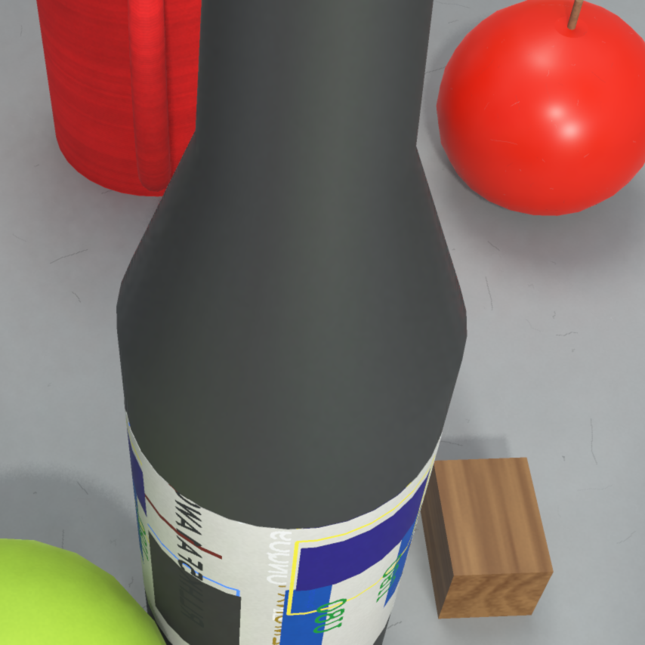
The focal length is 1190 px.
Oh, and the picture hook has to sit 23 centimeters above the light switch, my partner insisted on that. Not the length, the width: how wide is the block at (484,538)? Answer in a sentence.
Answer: The block at (484,538) has a width of 3.2 centimeters.
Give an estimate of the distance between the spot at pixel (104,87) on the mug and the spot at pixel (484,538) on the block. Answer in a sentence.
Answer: A straight line from the spot at pixel (104,87) on the mug to the spot at pixel (484,538) on the block would be 18 centimeters long.
